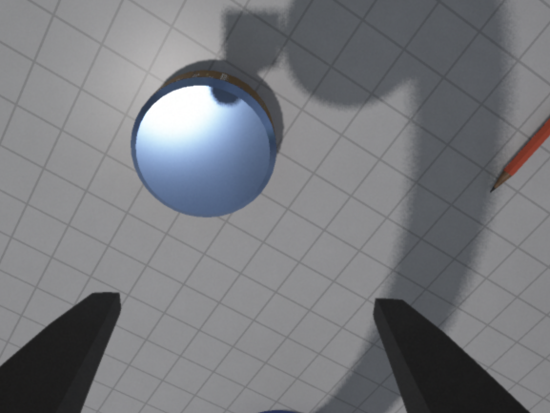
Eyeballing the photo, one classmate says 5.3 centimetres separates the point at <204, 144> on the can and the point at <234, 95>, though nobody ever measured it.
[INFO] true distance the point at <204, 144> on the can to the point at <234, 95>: 3.2 centimetres
